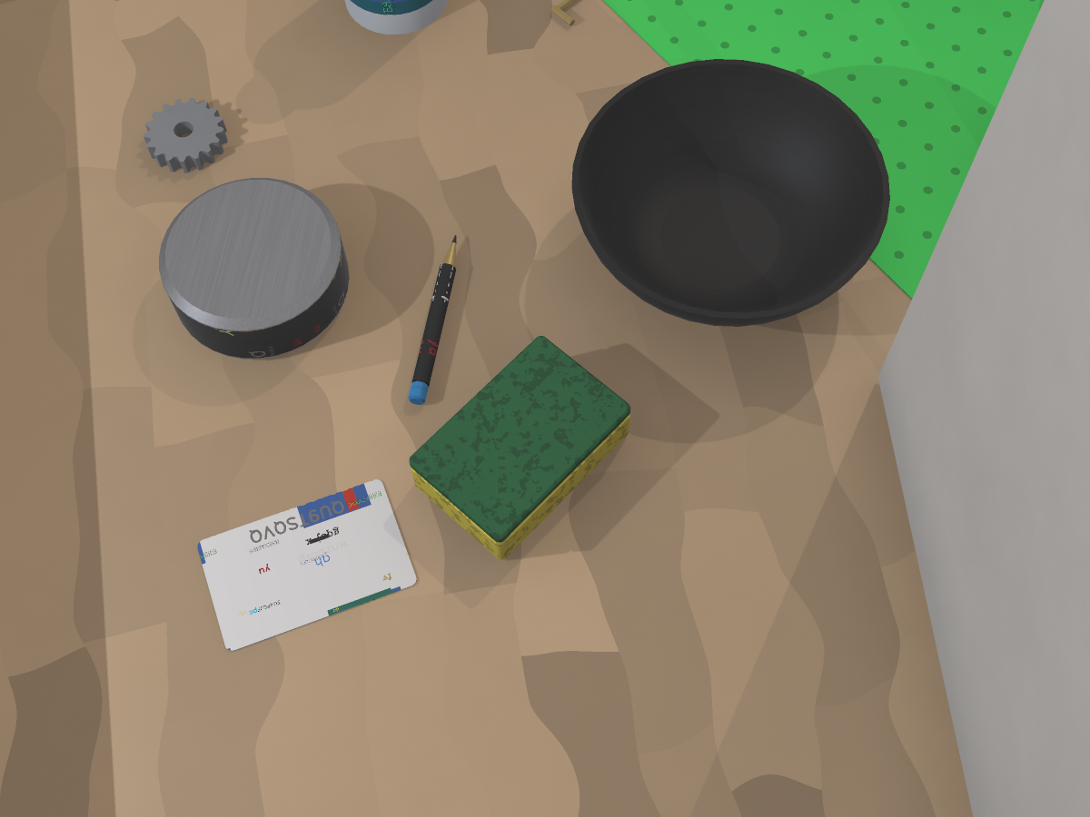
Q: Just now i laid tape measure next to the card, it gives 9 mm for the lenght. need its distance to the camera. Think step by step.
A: 9 mm can't be right, so I'll go by the picture.
Real size ≈ 8.5 cm
Opposite edges: (212, 597), (398, 531)
Size in pixels = sqrt((398 - 212)^2 + (597 - 531)^2) = 197 px
Focal length ≈ 1340 px
Depth = focal length * real size / size in pixels = 1340 * 8.5 / 197 = 57.8 cm
